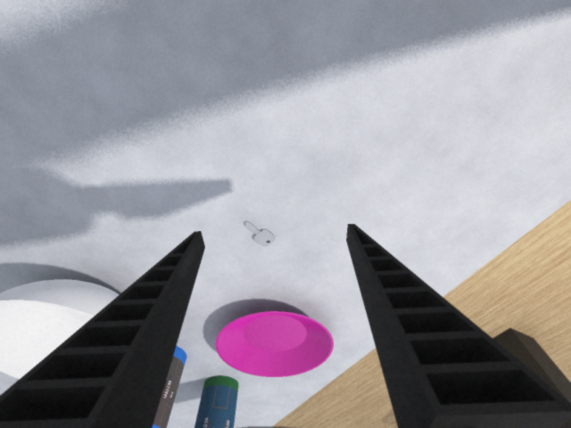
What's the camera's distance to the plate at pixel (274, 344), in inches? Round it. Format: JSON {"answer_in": 16}
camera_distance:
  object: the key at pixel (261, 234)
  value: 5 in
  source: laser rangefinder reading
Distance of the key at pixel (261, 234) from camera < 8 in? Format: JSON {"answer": true}
